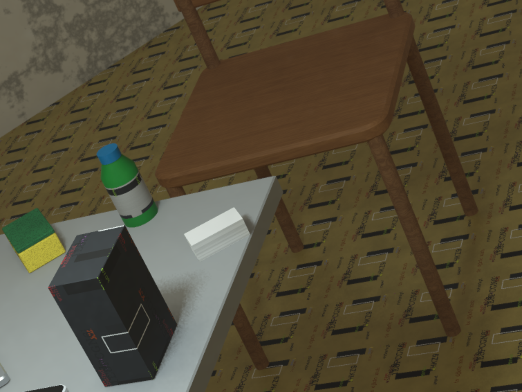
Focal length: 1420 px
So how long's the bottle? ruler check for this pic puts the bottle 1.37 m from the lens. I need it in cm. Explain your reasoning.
Distance ≈ 137.0 cm (from the question)
Endpoints: (105, 146), (144, 223)
Size in the image = √((144 - 105)² + (223 - 146)²) = 86 px
Real size = distance × size in the image / focal length = 137.0 × 86 / 1420 = 8.3 cm
